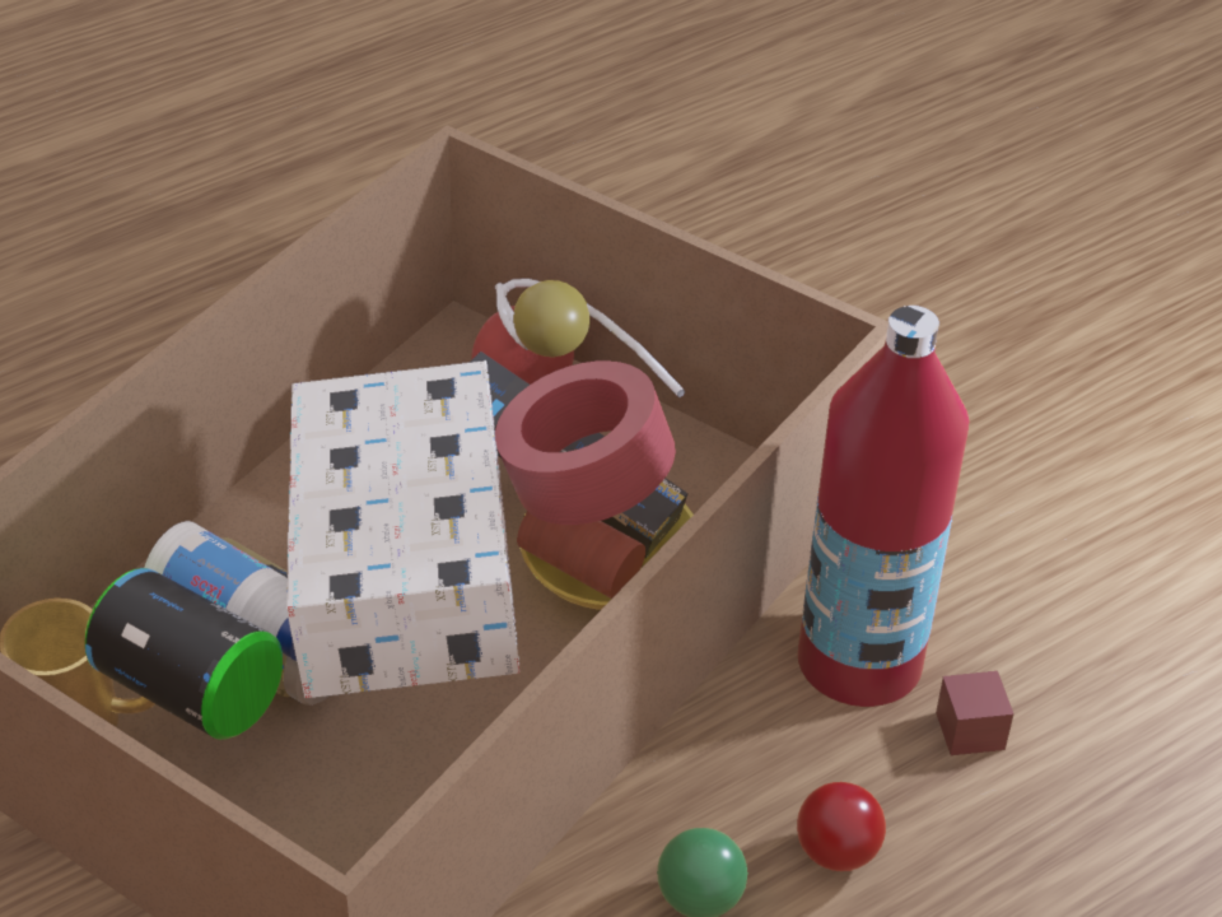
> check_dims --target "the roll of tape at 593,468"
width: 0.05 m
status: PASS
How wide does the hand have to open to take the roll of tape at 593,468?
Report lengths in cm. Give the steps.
Physical span = 5.0 cm (your figure)
There's nothing to calculate: the width is 5.0 cm.
